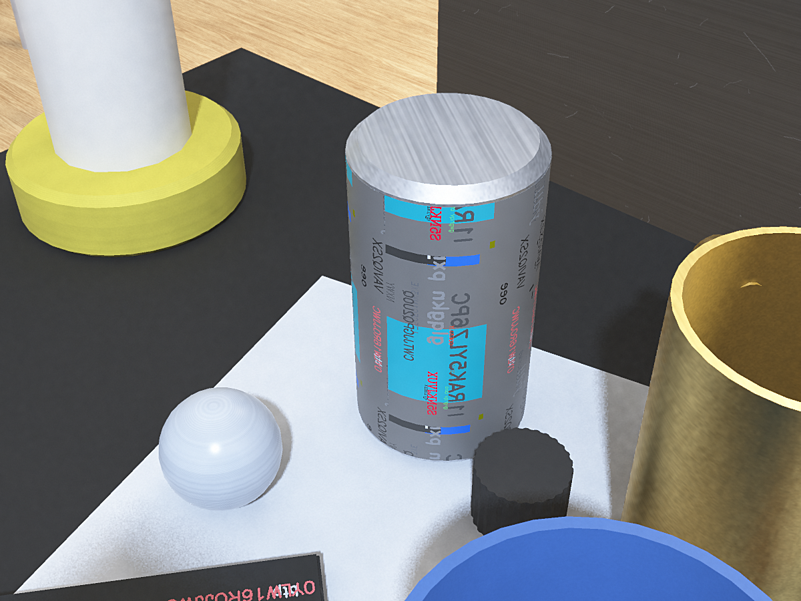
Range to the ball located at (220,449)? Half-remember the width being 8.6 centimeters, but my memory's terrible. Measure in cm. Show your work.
True size ≈ 4.2 cm
Edge pixels: (158, 449), (282, 449)
Size in the image = 282 - 158 = 124 px
Focal length ≈ 980 px
Distance = focal length · true size / size in the image = 980 · 4.2 / 124 = 33.2 cm
